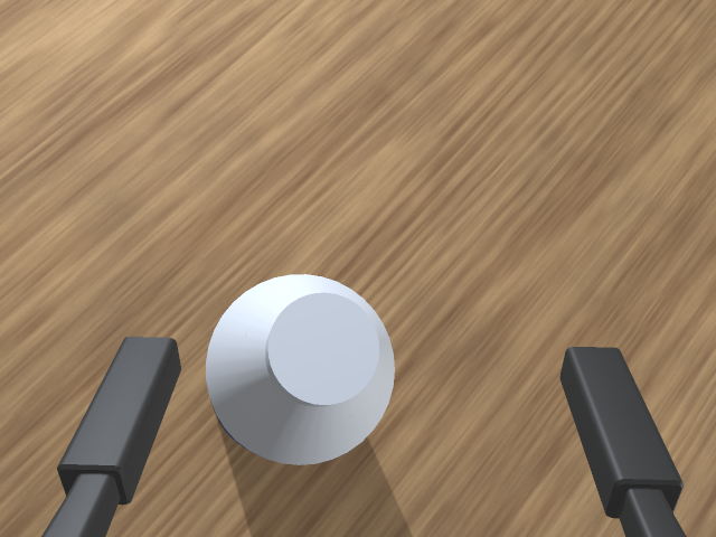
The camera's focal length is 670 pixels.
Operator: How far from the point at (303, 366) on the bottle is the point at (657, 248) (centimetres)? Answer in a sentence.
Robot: A string stretched from the point at (303, 366) on the bottle to the point at (657, 248) would measure 29.9cm.
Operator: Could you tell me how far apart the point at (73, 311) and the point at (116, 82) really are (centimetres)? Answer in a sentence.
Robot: The straight-line distance between the point at (73, 311) and the point at (116, 82) is 12.6cm.
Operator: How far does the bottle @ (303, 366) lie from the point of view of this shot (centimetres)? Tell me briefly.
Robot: The bottle @ (303, 366) is at a depth of 17.5cm.
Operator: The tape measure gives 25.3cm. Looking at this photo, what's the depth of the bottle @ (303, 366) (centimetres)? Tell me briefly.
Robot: The depth of the bottle @ (303, 366) is 25.3cm.
